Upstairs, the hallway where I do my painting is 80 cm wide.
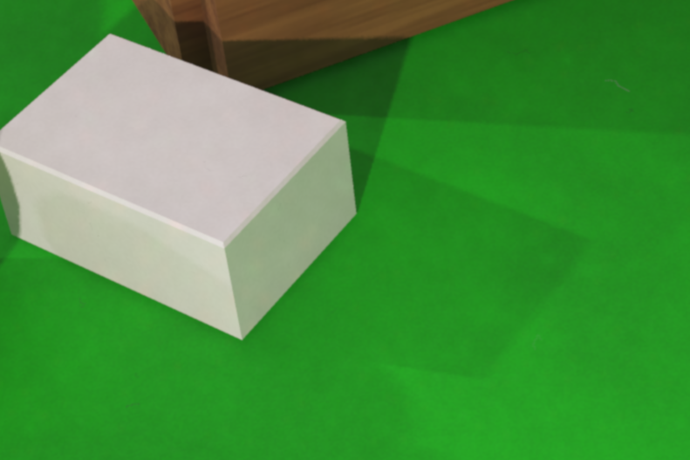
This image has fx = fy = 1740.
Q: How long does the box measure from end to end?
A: 7.8 cm
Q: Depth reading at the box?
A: 38.9 cm
